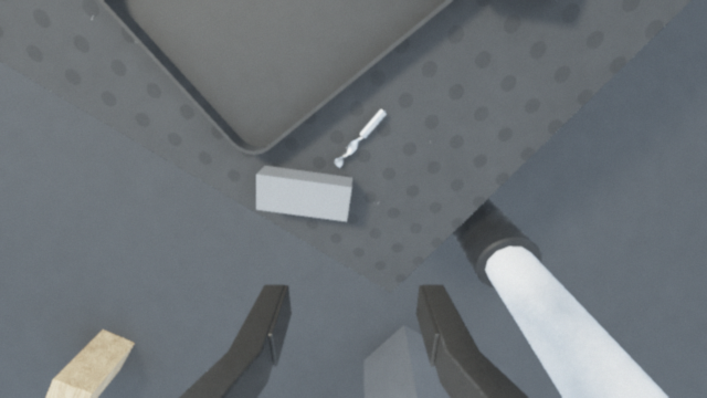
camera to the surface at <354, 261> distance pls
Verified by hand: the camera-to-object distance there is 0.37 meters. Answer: 0.37 meters
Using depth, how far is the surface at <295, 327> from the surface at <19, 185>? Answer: 1.331 meters
